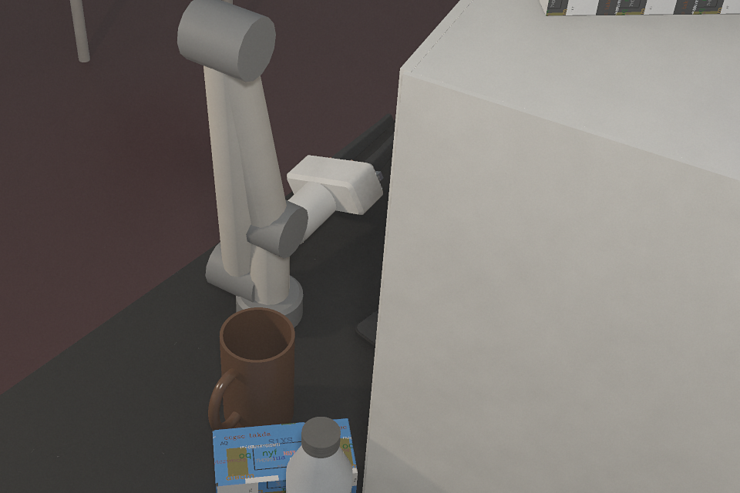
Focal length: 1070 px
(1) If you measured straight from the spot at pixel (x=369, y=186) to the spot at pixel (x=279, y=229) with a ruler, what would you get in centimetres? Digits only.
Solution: 17.7
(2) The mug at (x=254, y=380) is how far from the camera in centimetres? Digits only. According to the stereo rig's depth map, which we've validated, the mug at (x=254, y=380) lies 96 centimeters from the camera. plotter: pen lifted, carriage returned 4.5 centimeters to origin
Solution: 96
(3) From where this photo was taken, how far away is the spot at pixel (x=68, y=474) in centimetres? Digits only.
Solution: 97.6
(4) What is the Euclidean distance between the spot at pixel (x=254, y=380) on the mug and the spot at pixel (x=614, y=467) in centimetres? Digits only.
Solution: 35.8
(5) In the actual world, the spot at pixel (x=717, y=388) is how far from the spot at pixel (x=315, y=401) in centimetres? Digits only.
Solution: 49.4
